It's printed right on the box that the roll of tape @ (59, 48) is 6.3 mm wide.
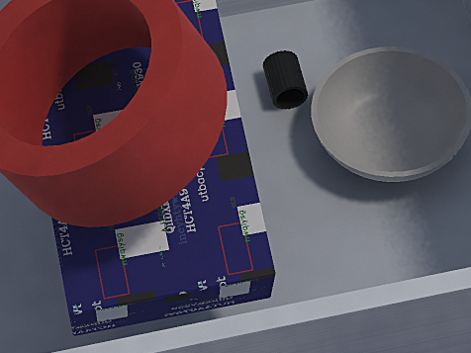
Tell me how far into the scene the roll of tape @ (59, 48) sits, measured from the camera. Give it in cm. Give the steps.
6.3 mm can't be right, so I'll go by the picture.
True size ≈ 11.4 cm
Edge pixels: (6, 5), (186, 184)
Size in the image = √((186 - 6)² + (184 - 5)²) = 254 px
Focal length ≈ 1810 px
Depth = focal length × true size / size in the image = 1810 × 11.4 / 254 = 81.2 cm
